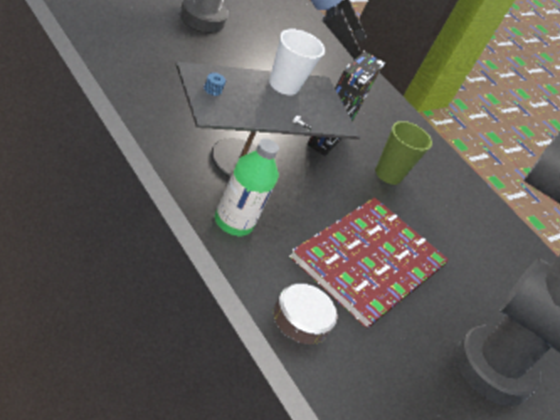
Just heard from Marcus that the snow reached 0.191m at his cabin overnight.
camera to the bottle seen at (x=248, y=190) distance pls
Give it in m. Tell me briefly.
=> It's 1.209m away.
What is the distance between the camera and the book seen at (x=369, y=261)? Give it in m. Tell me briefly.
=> Approximately 1.318m.
